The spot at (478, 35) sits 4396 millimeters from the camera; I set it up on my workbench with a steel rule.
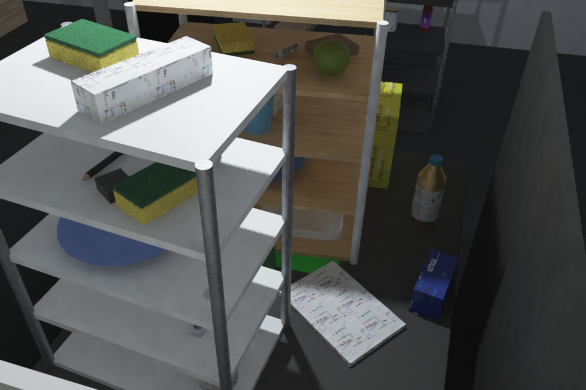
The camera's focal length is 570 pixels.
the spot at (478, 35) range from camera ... 4396 millimeters.
